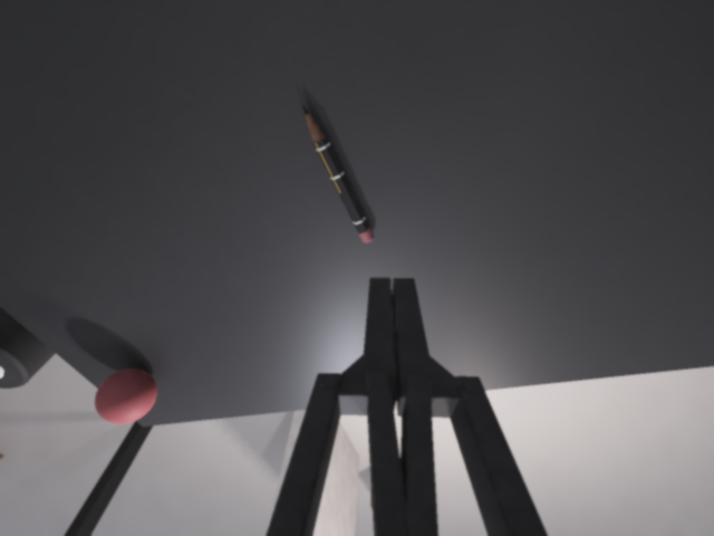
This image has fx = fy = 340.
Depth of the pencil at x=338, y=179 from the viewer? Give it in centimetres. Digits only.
21.8
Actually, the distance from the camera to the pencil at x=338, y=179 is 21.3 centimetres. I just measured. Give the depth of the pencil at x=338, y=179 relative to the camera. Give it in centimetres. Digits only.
21.3
